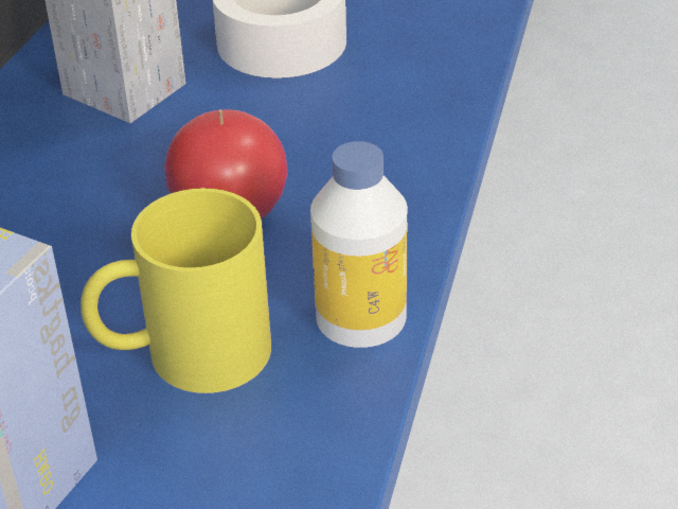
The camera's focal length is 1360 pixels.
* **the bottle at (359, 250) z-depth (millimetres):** 801
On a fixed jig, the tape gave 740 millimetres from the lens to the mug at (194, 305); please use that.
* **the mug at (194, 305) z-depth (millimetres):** 740
